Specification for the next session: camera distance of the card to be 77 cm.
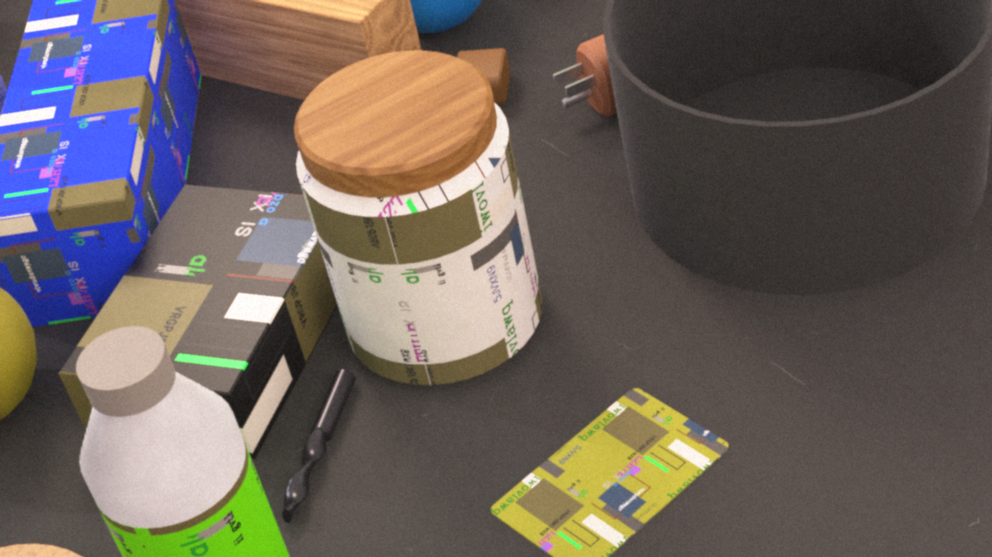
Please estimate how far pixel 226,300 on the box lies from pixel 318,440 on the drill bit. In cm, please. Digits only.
7.5
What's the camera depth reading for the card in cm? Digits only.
69.4
